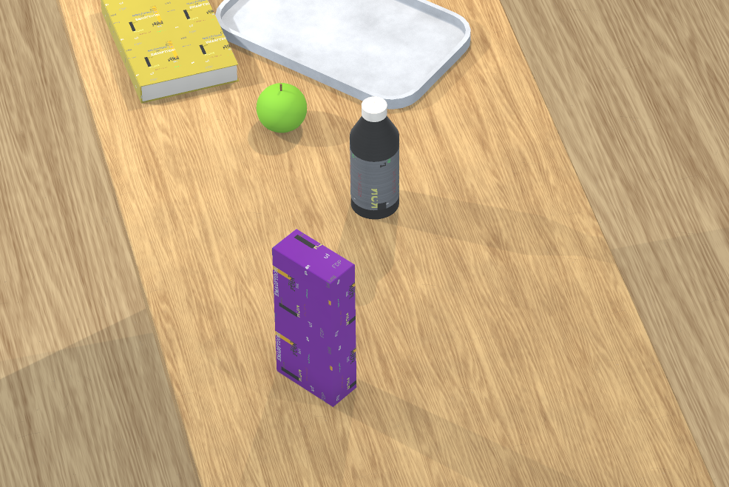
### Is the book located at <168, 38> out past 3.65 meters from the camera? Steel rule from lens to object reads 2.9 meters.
no

